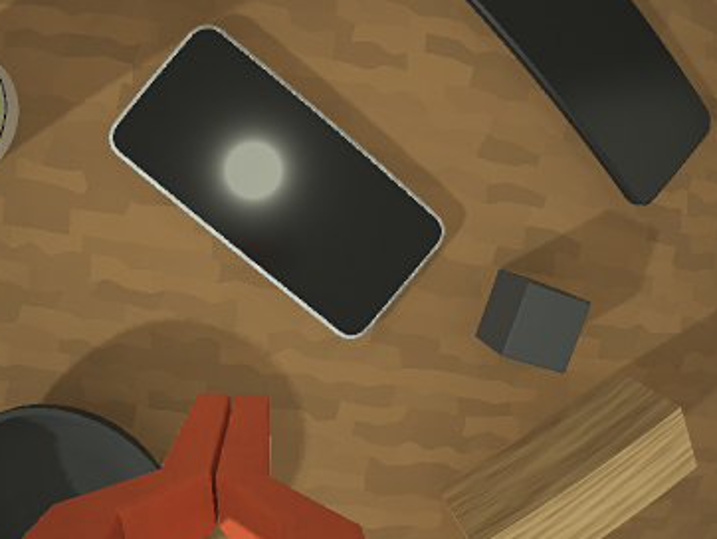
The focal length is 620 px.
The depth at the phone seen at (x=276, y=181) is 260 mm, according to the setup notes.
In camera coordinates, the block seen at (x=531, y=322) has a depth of 263 mm.
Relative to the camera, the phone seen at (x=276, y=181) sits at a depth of 260 mm.
